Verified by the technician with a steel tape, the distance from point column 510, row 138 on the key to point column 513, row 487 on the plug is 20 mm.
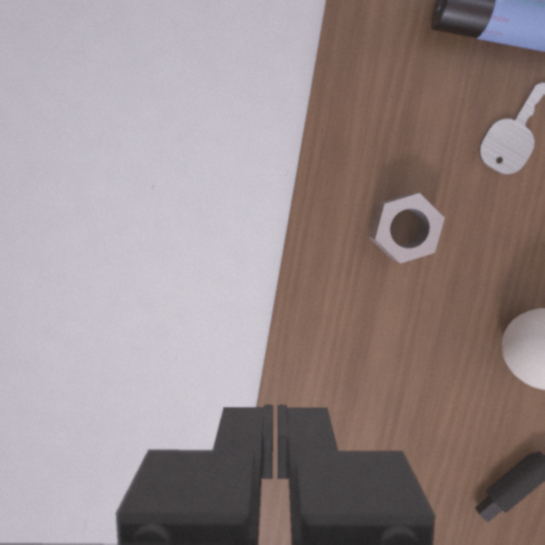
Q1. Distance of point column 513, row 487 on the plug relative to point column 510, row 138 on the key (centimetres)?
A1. About 19.8 cm, going by the photo. Is 20 mm a typo?

